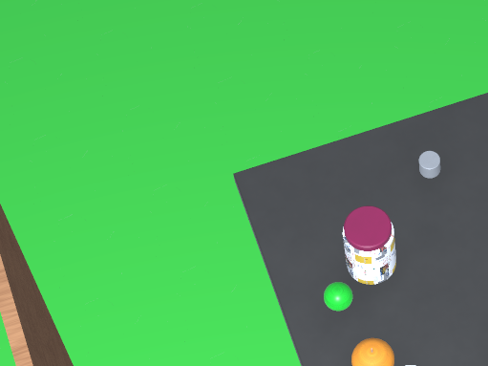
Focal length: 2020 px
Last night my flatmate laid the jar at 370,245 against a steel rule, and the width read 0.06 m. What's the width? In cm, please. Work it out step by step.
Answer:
Physical size ≈ 6.0 cm (your figure)
There's nothing to calculate: the width is 6.0 cm.
